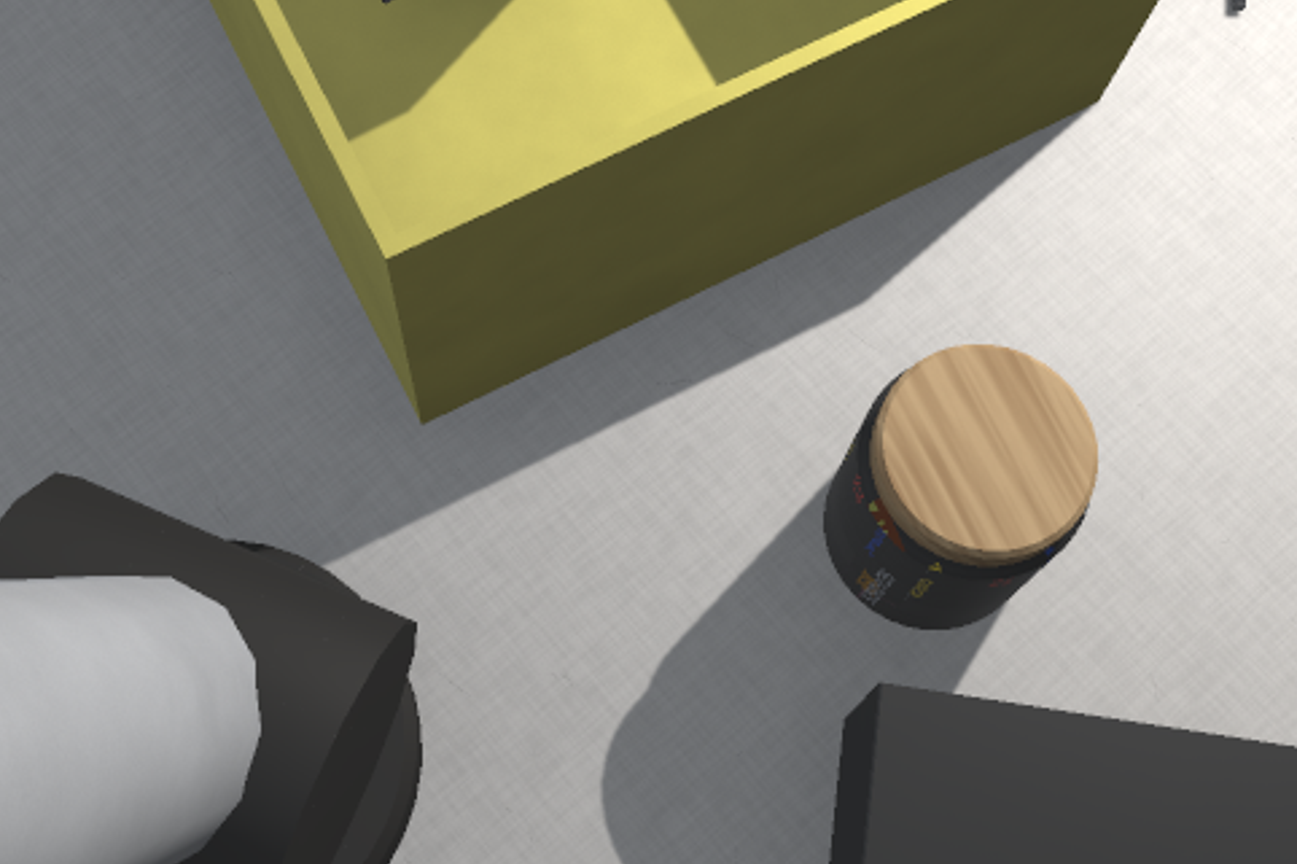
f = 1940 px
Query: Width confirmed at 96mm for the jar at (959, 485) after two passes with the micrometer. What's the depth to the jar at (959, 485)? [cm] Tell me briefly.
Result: 79.1cm.
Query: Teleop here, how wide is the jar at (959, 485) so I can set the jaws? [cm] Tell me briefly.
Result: 9.6cm
